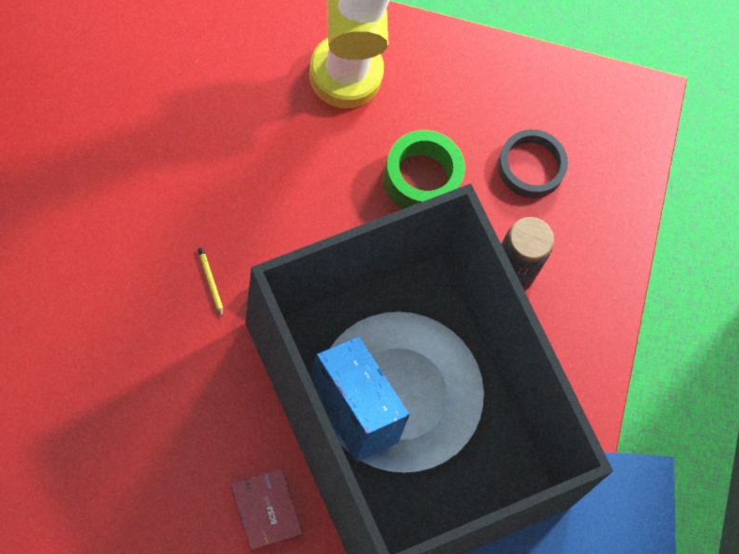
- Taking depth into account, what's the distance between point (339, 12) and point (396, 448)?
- About 2 ft apart.
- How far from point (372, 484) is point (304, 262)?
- I'd say 1 ft.
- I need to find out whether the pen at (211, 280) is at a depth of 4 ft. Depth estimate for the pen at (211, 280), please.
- It's roughly 7 ft from the lens.
